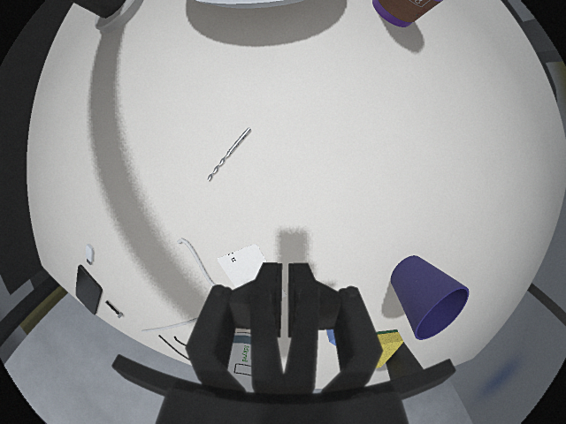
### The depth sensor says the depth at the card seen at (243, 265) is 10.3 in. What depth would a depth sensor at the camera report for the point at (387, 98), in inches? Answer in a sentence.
The point at (387, 98) is at a depth of 7.7 in.

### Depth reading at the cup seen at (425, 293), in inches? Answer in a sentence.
The distance from the camera to the cup seen at (425, 293) is 7.3 in.

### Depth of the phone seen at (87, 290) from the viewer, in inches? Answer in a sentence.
The z-distance from the camera to the phone seen at (87, 290) is 11 in.

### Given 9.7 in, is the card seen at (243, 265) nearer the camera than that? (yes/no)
no

